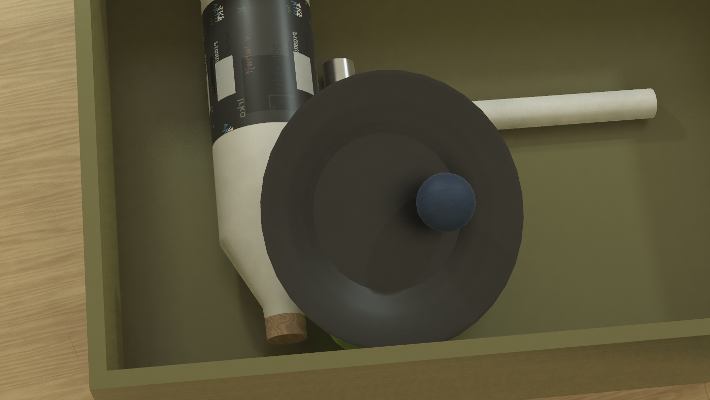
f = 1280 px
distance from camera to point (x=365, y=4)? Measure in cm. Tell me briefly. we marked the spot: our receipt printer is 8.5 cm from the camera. The z-distance from the camera to point (x=365, y=4) is 110.3 cm.
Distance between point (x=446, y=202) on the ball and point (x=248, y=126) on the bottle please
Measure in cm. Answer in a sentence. A string stretched from point (x=446, y=202) on the ball to point (x=248, y=126) on the bottle would measure 16.6 cm.
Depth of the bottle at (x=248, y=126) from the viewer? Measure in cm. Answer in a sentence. Relative to the camera, the bottle at (x=248, y=126) sits at a depth of 96 cm.
